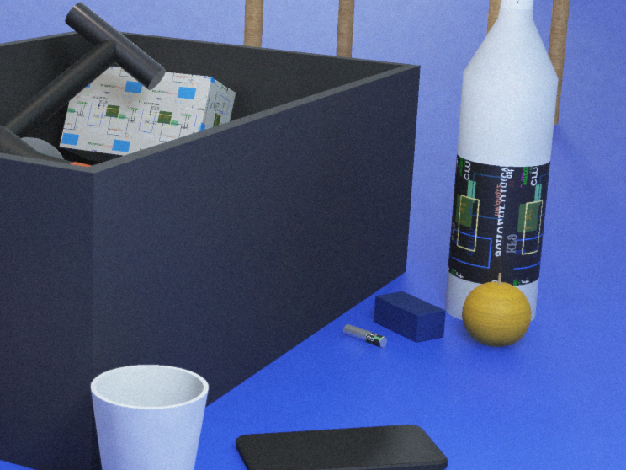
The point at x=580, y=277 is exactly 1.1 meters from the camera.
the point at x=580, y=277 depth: 1.1 meters
